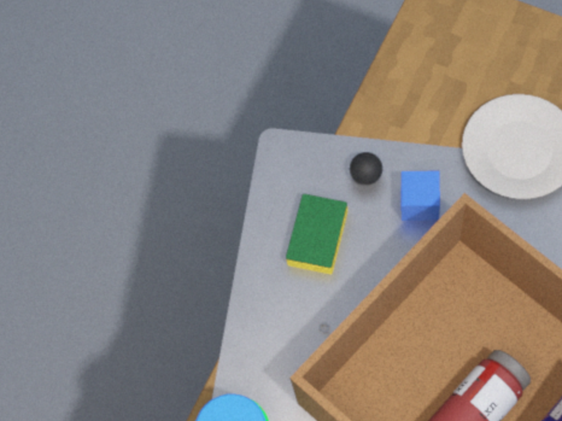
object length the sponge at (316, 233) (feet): 0.3
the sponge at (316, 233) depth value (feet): 4.7
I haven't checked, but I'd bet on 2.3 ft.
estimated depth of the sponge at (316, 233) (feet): 4.7
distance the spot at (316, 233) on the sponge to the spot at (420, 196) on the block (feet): 0.5
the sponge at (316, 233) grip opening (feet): 0.2
